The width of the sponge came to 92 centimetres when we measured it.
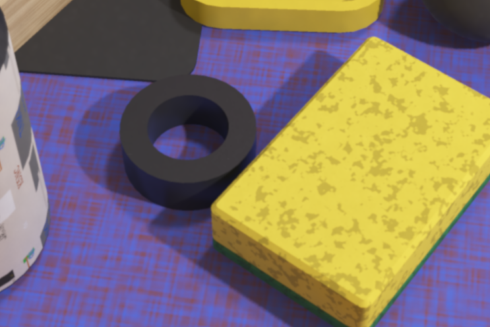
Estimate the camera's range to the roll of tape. 49.3 centimetres
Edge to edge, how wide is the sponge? That 92 centimetres doesn't fit this picture. I'd estimate 7.3 centimetres.
